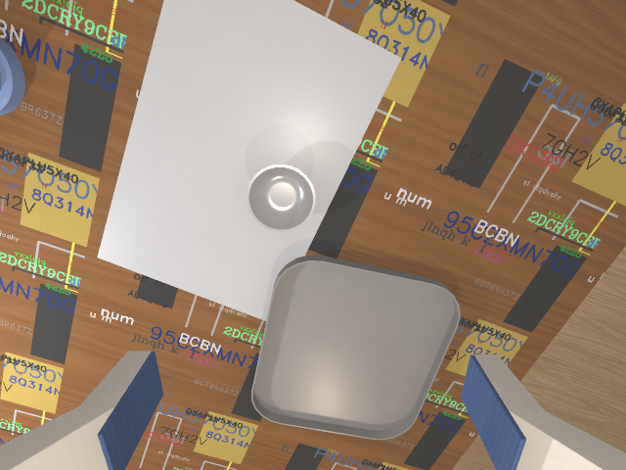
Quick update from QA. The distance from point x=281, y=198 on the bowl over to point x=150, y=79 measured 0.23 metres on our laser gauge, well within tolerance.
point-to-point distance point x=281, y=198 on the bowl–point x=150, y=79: 0.23 metres
